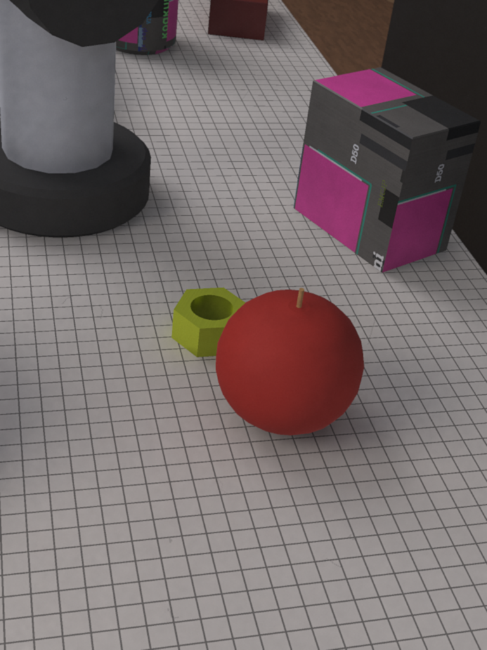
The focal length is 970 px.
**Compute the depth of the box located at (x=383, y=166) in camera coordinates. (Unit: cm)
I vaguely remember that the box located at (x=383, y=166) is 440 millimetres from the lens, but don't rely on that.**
About 60.7 cm.

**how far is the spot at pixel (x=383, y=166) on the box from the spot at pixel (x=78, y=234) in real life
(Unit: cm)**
About 20 cm.

